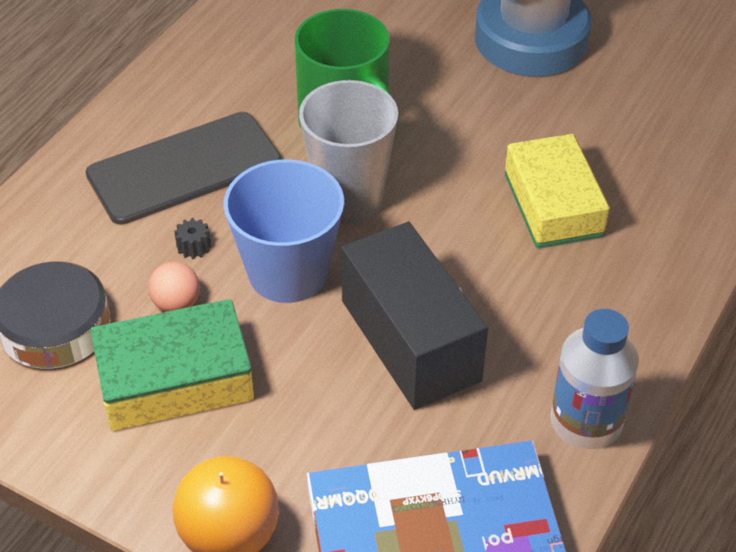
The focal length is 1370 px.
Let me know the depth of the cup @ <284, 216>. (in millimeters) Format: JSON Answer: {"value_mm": 1099}
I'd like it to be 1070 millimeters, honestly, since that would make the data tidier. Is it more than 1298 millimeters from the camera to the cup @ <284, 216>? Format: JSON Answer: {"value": false}
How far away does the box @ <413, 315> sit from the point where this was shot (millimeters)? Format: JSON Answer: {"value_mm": 986}
